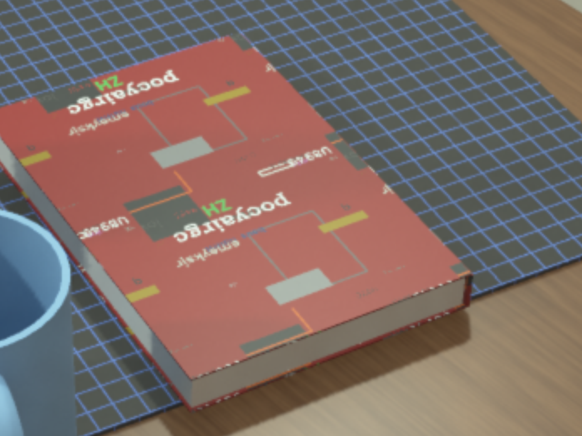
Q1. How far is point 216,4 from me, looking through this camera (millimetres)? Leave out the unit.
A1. 1121

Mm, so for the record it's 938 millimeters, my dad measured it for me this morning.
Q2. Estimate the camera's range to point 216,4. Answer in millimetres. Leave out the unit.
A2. 938

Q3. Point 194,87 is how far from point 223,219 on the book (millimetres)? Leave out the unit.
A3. 79

